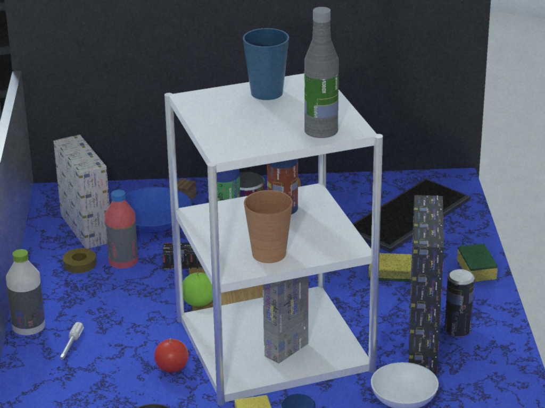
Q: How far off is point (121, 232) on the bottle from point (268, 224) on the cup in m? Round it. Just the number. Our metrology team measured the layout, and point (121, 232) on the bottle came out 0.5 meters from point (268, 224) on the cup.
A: 0.5
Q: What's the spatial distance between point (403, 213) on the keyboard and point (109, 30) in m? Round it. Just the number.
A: 0.7
